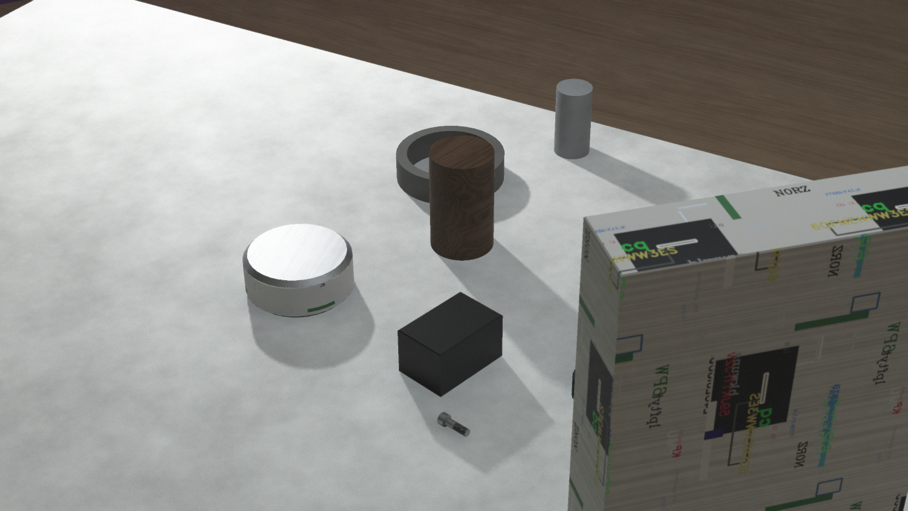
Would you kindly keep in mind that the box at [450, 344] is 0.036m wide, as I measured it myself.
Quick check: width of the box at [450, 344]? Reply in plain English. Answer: From what you told me, 0.036m.
